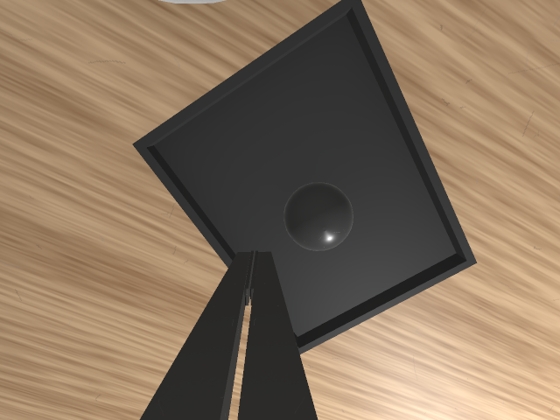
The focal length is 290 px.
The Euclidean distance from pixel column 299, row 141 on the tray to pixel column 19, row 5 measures 174 mm.
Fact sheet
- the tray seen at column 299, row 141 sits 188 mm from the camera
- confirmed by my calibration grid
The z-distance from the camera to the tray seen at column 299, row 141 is 188 mm.
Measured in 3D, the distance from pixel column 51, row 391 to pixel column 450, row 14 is 408 mm.
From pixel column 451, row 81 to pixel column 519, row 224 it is 120 mm.
